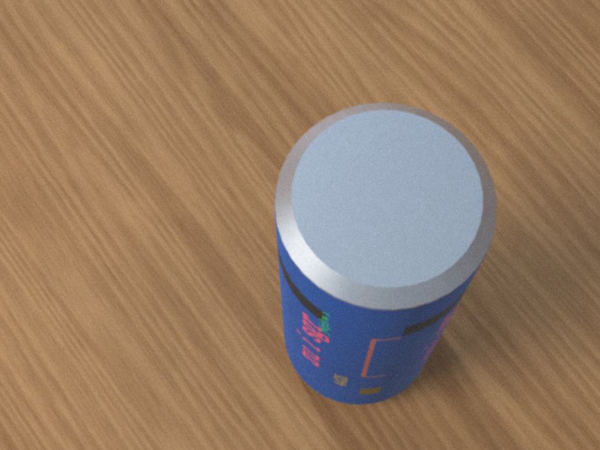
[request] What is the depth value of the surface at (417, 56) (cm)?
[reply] 39.3 centimetres.
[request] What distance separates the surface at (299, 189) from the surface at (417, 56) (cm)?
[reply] 18.2 centimetres.
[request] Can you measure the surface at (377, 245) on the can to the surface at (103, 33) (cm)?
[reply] 21.7 centimetres.
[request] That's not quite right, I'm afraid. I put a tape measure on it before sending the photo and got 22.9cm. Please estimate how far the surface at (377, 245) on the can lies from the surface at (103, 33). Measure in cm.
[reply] 22.9 centimetres.
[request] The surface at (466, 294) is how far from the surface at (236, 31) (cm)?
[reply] 15 centimetres.
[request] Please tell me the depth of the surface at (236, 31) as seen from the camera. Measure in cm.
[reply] 42 centimetres.
